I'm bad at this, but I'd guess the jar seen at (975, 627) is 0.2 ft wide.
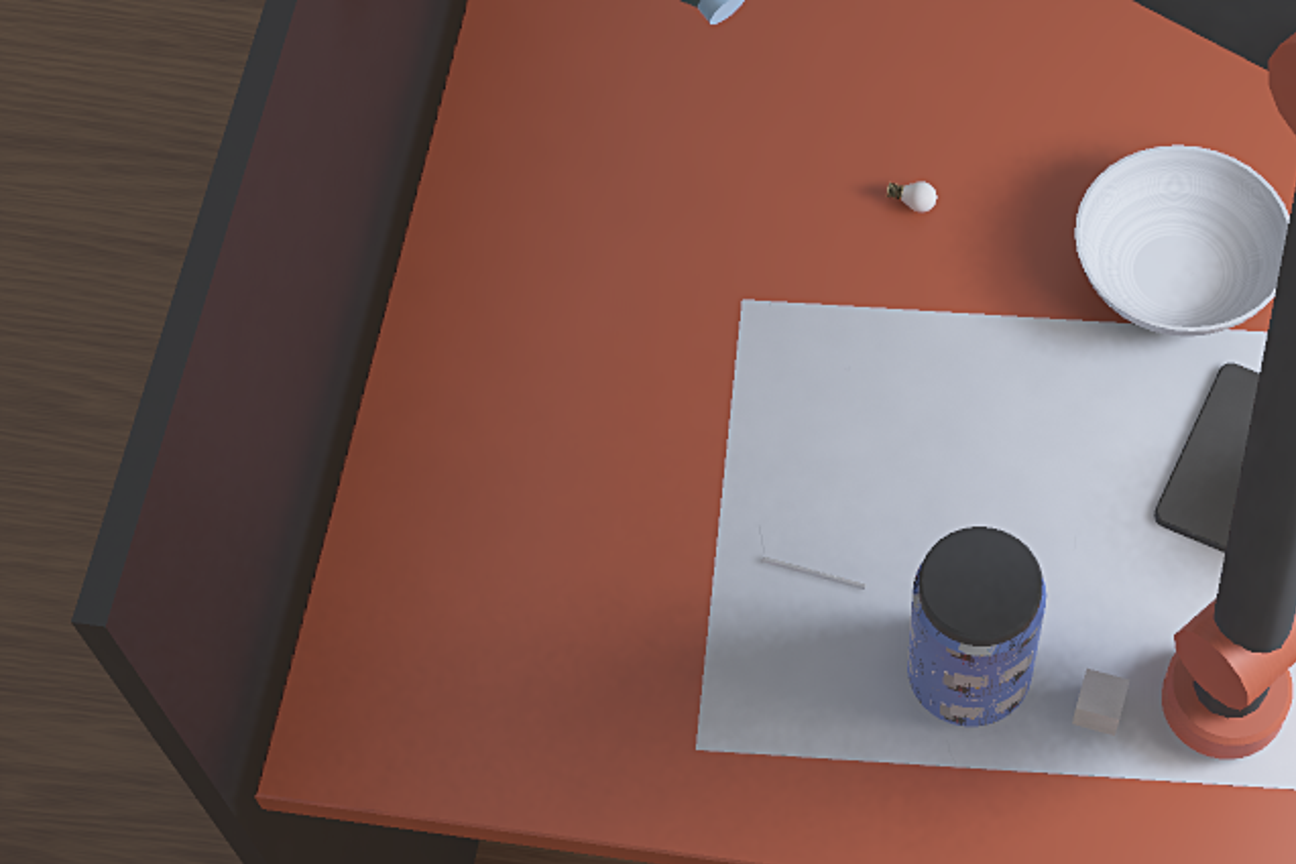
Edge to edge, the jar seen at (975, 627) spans 0.3 ft.
